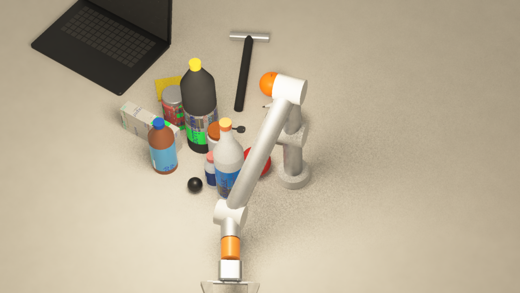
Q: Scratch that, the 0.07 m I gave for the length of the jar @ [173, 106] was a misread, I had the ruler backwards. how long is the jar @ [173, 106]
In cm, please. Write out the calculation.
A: Distance: about 337.1 cm
Edges: (169, 85), (175, 125)
Apparent size = sqrt((175 - 169)^2 + (125 - 85)^2) = 40 px
Focal length: about 1280 px
True size = distance * apparent size / focal length = 337.1 * 40 / 1280 = 10.5 cm
